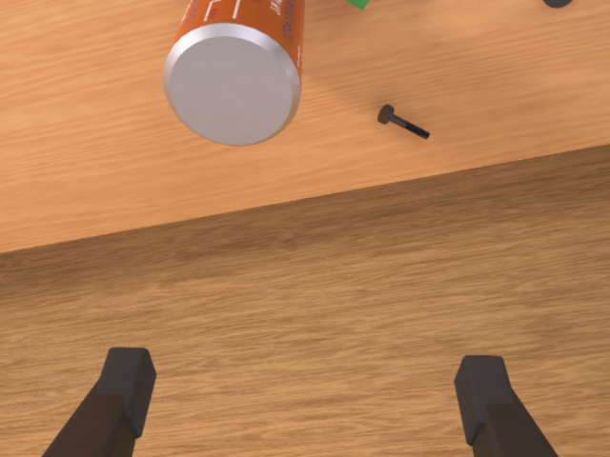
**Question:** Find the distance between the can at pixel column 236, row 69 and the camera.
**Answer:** 244 mm

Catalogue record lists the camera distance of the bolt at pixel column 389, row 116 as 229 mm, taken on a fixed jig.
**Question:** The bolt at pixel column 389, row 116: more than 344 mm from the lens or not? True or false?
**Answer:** false

